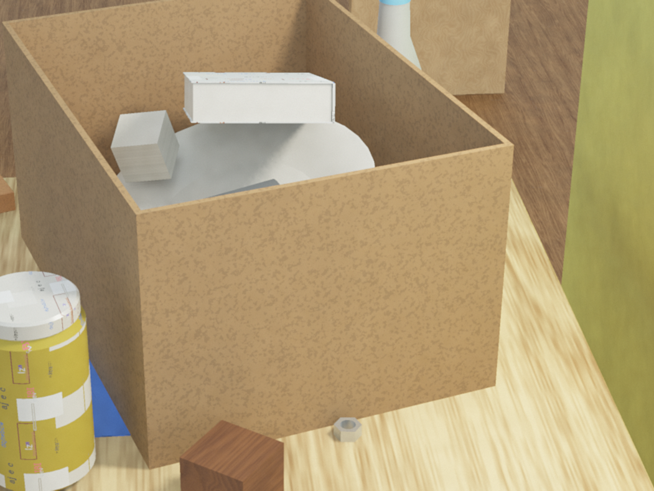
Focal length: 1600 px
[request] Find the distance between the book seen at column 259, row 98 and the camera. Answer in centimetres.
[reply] 129.7
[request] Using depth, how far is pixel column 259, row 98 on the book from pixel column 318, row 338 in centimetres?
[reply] 21
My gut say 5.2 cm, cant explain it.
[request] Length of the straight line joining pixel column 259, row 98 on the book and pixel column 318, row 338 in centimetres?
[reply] 21
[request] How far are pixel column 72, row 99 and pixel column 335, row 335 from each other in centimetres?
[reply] 41
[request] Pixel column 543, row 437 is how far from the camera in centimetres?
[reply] 126
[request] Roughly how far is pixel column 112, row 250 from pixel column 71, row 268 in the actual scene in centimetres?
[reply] 16.4
